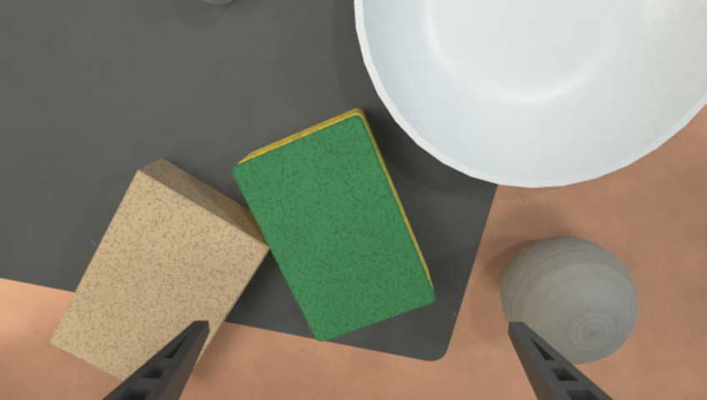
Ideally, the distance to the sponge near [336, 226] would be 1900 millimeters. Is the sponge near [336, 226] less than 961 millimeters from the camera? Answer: Yes
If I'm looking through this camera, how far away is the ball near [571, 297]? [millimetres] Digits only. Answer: 188
